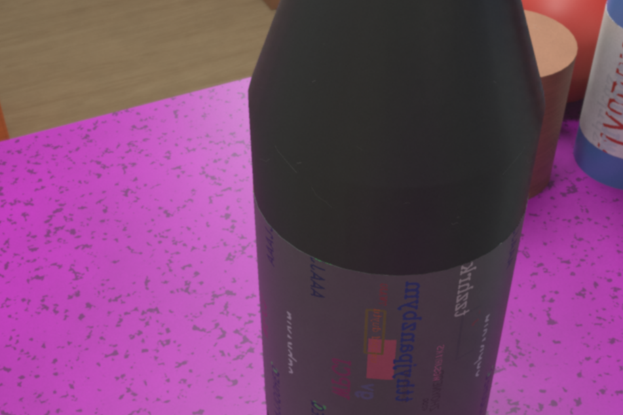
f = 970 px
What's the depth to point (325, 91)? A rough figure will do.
0.17 m
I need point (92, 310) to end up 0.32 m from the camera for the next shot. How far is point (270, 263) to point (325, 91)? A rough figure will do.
0.05 m
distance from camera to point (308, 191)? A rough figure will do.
0.19 m
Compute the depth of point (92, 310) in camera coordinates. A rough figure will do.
0.34 m
